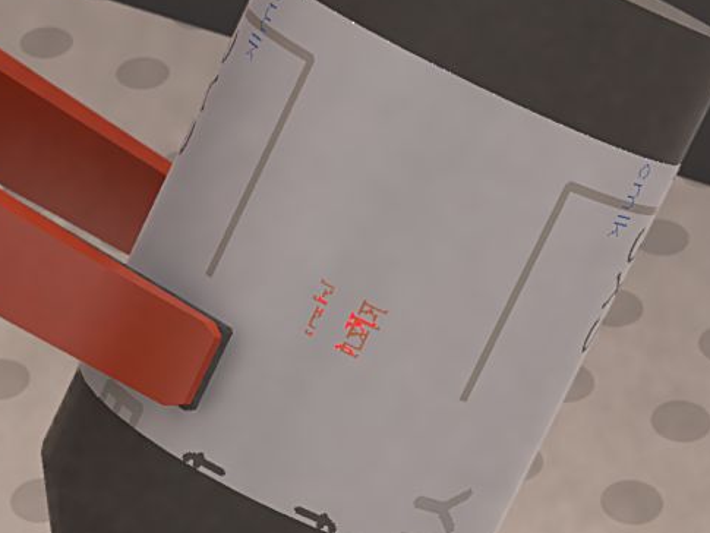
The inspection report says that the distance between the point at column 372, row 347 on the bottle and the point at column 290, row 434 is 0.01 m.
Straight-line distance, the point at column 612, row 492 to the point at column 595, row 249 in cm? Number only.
19.9
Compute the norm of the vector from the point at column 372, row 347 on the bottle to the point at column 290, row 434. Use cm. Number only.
1
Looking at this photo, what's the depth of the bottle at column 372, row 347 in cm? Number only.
24.6
